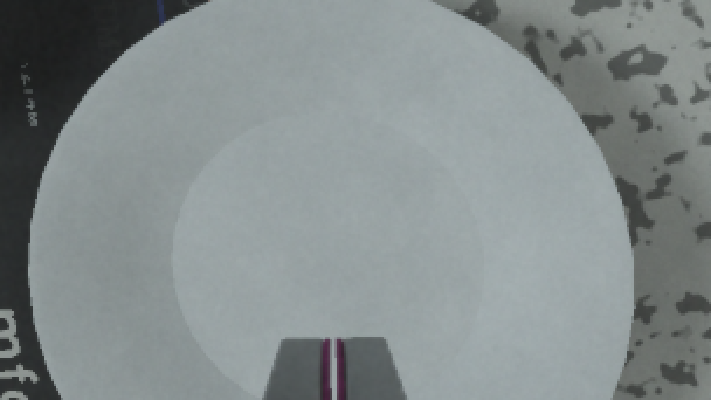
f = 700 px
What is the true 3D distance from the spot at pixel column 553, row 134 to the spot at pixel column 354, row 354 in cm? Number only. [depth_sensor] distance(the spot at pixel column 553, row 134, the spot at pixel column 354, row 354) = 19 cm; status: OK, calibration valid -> 19
